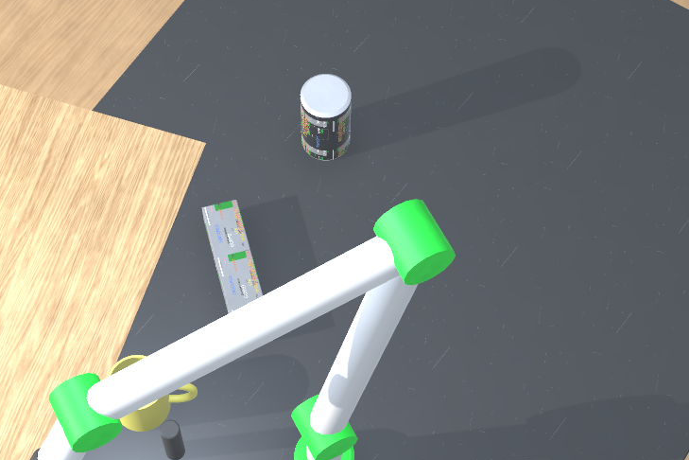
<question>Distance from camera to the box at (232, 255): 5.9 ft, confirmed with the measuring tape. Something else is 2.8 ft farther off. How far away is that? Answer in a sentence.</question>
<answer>That would be 8.7 ft.</answer>
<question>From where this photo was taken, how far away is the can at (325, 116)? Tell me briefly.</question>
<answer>5.9 ft.</answer>
